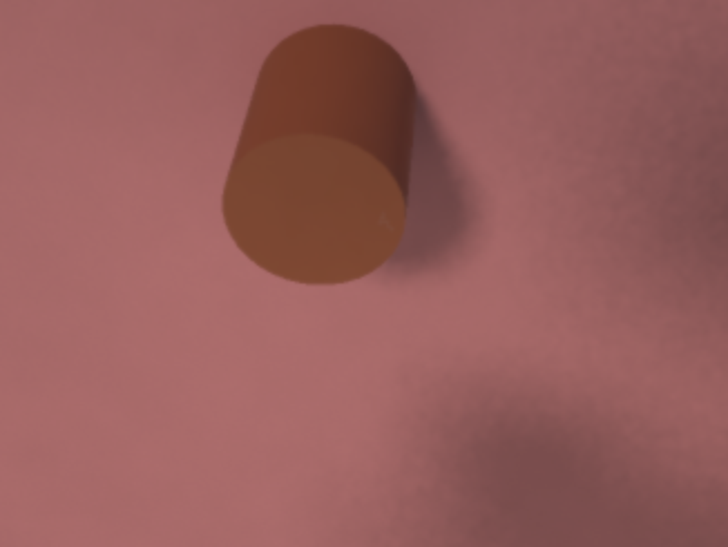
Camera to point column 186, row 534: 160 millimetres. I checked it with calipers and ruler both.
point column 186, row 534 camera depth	160 millimetres
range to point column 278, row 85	99 millimetres
